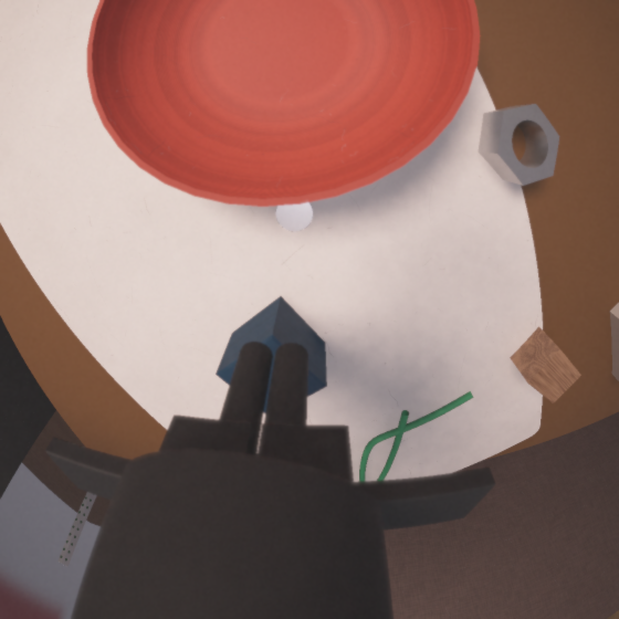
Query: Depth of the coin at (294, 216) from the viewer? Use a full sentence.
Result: The depth at the coin at (294, 216) is 14.9 centimeters.
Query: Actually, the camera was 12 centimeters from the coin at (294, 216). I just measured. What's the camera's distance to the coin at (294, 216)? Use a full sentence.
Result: The z-distance from the camera to the coin at (294, 216) is 12 centimeters.
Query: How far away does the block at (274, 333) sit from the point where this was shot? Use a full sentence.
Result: The camera sees the block at (274, 333) at a depth of 11.4 centimeters.
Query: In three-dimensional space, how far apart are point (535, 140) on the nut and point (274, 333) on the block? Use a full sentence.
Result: Between point (535, 140) on the nut and point (274, 333) on the block, the distance is 13.8 centimeters.
